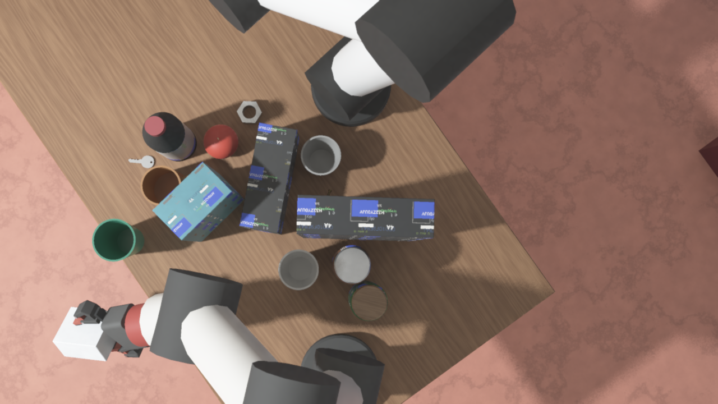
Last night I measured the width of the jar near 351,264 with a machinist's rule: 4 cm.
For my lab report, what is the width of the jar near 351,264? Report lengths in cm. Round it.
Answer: 4 cm wide.
